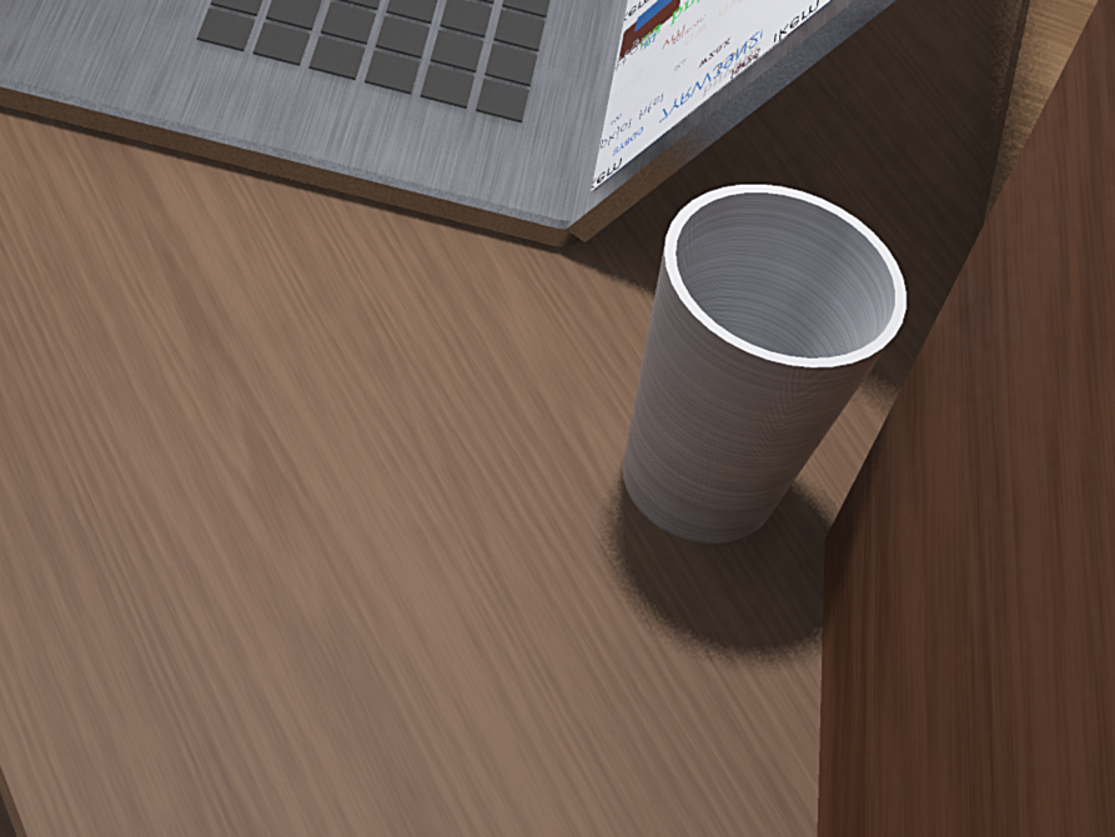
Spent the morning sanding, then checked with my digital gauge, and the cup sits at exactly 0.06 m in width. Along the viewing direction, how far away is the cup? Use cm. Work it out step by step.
True size ≈ 6.0 cm, as given
Opposite edges: (654, 301), (831, 424)
Apparent size = √((831 − 654)² + (424 − 301)²) = 216 px
Focal length ≈ 2210 px
Distance from the camera = focal length × true size ÷ apparent size = 2210 × 6.0 ÷ 216 = 61.4 cm
